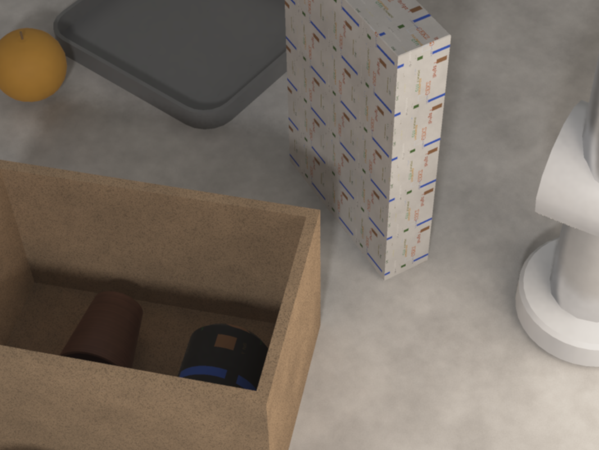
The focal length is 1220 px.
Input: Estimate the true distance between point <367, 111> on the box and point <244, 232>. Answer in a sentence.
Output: The Euclidean distance from point <367, 111> on the box to point <244, 232> measures 153 mm.
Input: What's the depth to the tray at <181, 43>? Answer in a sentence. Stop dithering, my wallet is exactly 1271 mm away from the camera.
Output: The range from the camera to the tray at <181, 43> is 1444 mm.
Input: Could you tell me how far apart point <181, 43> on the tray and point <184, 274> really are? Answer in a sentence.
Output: The straight-line distance between point <181, 43> on the tray and point <184, 274> is 393 mm.
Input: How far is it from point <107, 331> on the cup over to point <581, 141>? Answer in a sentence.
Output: As the crow flies, point <107, 331> on the cup to point <581, 141> is 449 mm.
